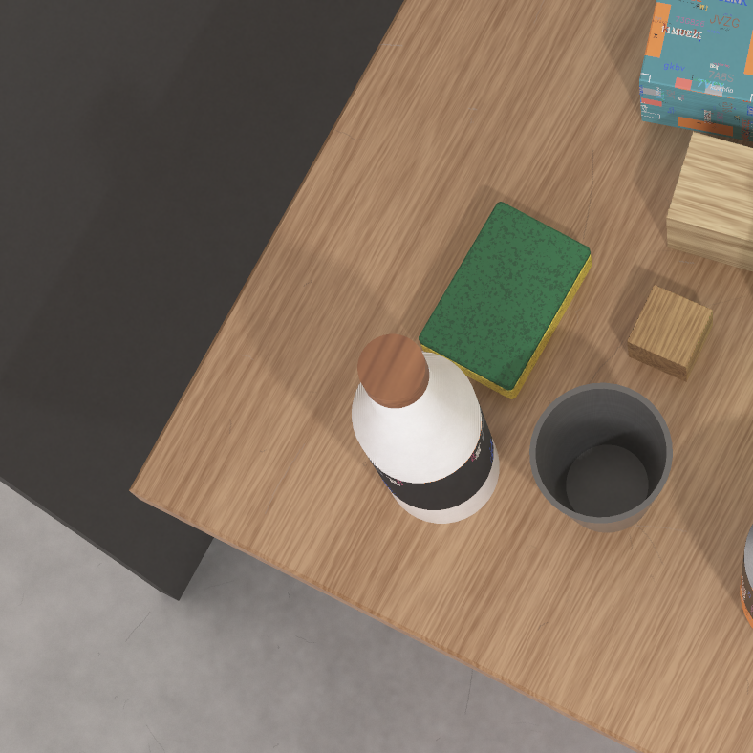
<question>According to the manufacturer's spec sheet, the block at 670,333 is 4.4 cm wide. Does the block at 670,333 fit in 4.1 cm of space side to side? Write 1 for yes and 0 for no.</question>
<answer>0</answer>
